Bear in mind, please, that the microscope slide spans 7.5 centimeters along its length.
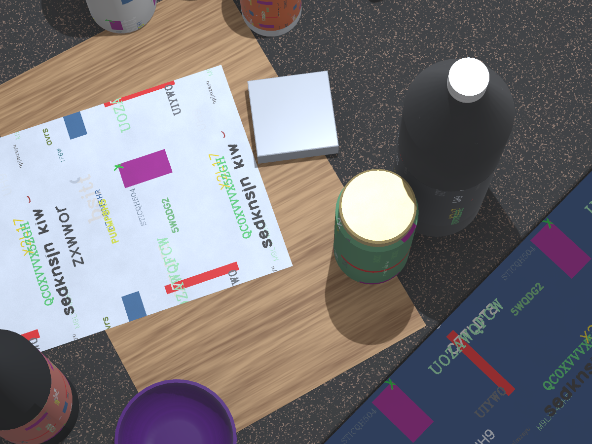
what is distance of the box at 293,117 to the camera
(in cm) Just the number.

140.7

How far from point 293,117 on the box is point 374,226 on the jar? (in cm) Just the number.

20.2

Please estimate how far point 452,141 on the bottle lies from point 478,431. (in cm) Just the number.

107

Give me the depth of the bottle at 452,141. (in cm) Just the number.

116

